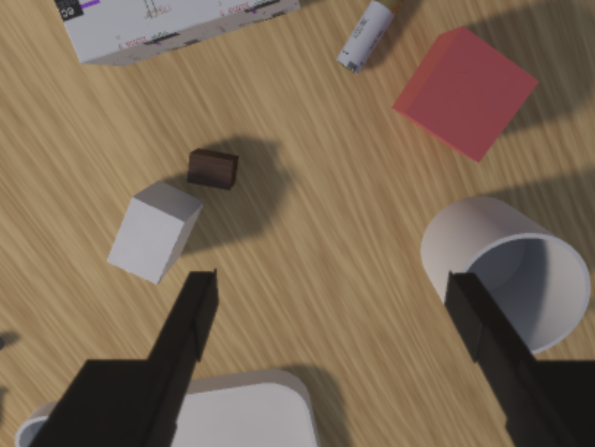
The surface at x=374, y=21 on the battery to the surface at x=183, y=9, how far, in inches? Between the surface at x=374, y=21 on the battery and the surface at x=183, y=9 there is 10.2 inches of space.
10.2 inches
